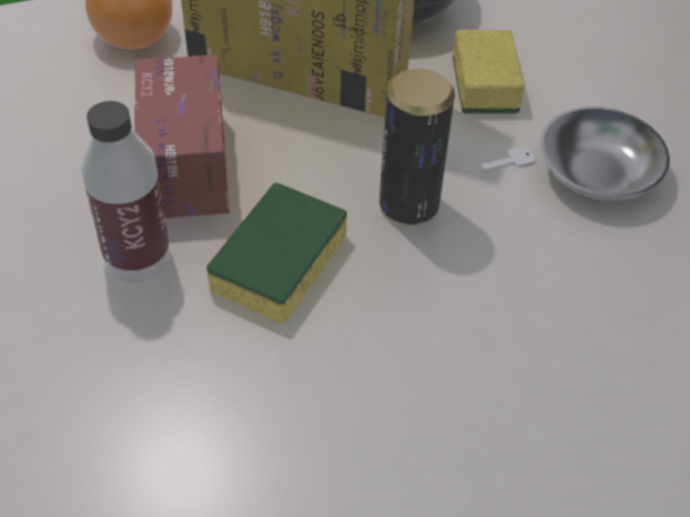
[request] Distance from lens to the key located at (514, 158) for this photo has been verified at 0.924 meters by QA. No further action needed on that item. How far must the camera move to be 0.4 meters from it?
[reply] 0.524 meters
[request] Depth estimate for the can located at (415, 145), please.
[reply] about 0.796 meters
